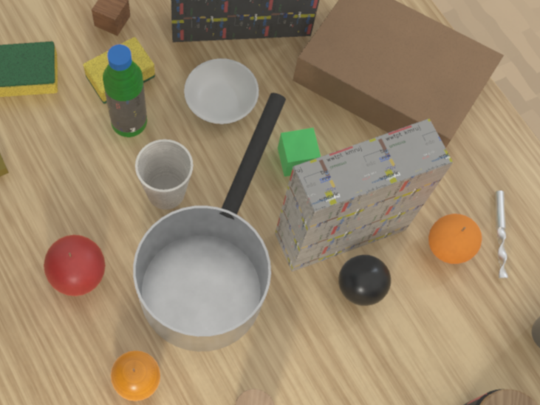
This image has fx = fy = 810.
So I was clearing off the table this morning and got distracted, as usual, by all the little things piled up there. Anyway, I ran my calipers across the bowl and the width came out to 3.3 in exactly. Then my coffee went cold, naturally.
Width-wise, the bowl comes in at 3.3 in.
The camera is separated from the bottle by 32.7 in.
